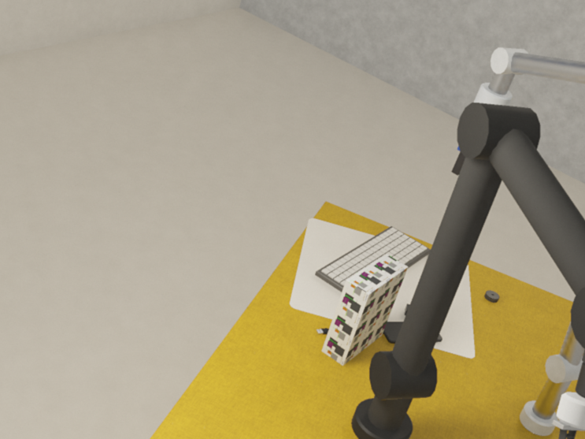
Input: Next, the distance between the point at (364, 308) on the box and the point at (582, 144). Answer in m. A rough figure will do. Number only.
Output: 3.7
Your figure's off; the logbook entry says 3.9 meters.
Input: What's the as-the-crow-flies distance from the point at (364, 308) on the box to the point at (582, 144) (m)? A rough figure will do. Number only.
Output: 3.9
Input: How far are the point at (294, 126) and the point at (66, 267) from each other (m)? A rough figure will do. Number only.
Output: 2
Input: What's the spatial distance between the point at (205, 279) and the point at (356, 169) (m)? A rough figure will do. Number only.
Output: 1.5
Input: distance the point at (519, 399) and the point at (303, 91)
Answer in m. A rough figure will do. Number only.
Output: 3.8
